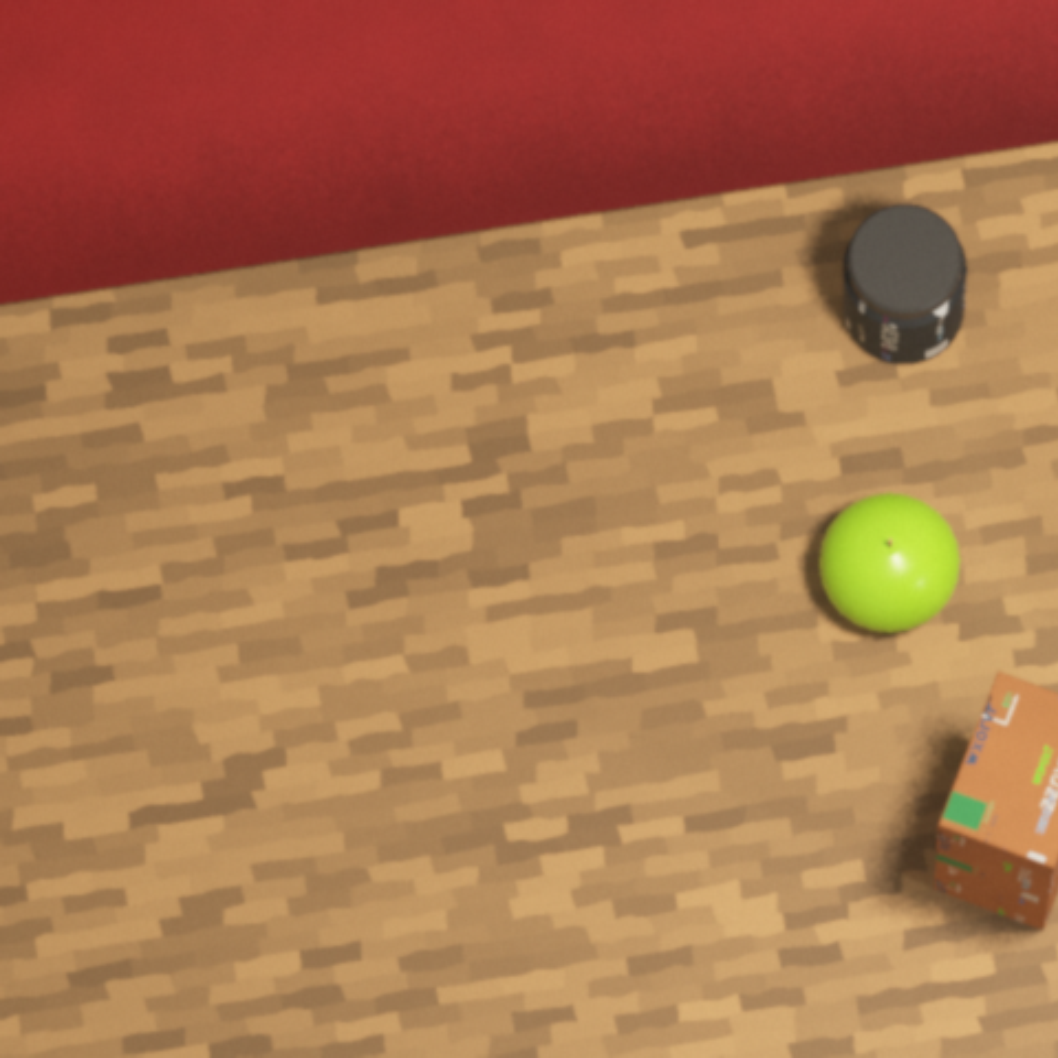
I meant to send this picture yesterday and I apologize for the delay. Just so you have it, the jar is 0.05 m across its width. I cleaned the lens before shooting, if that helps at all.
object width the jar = 0.05 m
